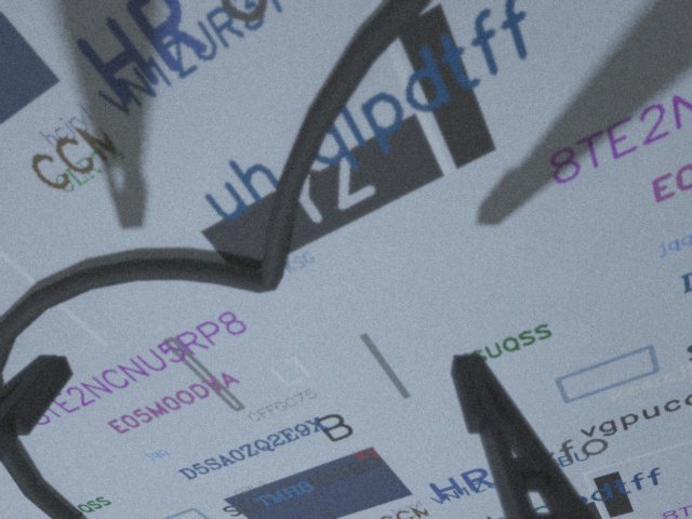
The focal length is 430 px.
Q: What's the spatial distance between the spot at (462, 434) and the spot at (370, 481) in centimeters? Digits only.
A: 4.7
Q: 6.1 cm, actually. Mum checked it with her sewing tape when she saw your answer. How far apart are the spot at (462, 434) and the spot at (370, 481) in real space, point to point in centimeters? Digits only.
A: 6.1
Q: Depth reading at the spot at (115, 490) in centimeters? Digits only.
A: 24.3
